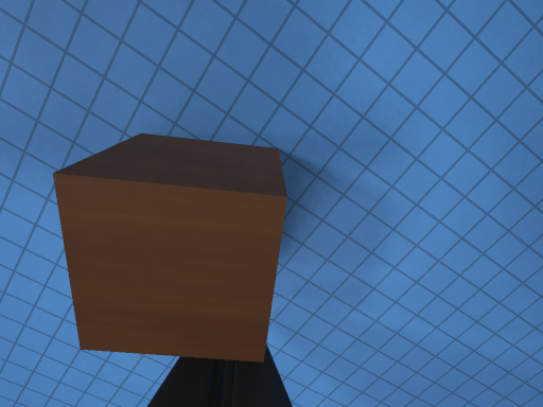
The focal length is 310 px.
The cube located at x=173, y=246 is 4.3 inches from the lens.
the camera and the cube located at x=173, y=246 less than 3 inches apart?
no
